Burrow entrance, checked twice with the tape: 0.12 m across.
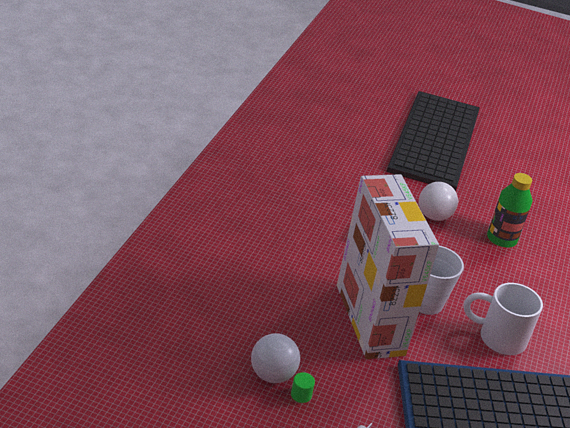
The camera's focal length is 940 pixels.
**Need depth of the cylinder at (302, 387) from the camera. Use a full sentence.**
The camera is separated from the cylinder at (302, 387) by 1.25 m.

